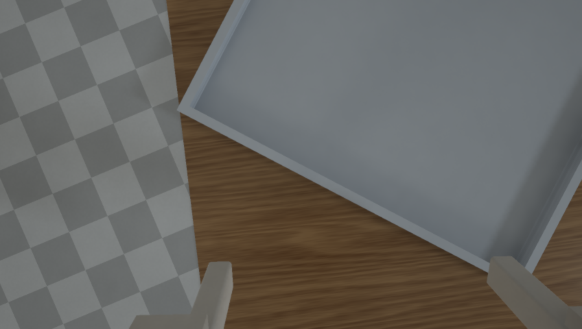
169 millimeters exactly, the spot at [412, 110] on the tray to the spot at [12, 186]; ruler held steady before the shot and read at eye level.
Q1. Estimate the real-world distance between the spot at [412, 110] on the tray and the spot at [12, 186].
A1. 169 millimeters.

